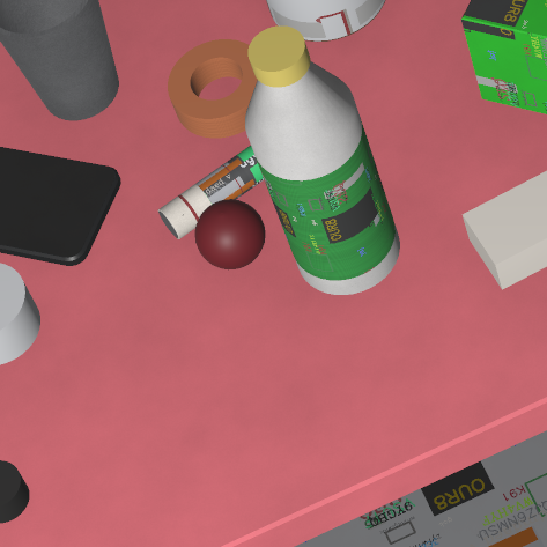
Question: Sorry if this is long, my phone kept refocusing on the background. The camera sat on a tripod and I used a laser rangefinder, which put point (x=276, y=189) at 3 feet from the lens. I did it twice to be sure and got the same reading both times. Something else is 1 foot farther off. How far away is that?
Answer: 4 feet.

